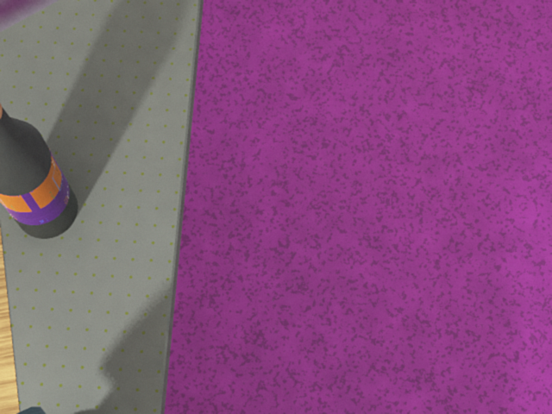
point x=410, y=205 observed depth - 1789 millimeters.
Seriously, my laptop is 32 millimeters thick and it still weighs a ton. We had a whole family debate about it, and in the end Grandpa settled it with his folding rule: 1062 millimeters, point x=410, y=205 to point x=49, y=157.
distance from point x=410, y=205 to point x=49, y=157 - 1062 millimeters.
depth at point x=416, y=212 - 1784 millimeters.
